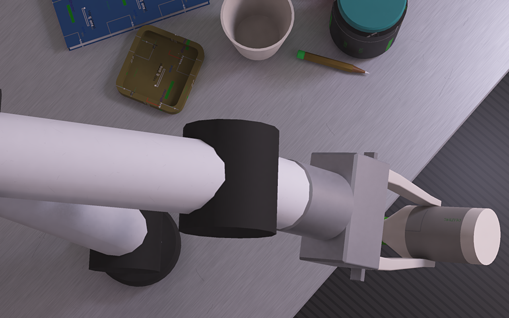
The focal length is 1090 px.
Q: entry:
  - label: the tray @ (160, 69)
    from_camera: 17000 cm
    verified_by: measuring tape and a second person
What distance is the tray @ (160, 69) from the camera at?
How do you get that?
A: 17000 cm can't be right, so I'll go by the picture.
Actual size: about 9.2 cm
Endpoints: (127, 55), (193, 83)
Size in the image = sqrt((193 - 127)^2 + (83 - 55)^2) = 72 px
Depth = focal length * actual size / size in the image = 1090 * 9.2 / 72 = 139.3 cm
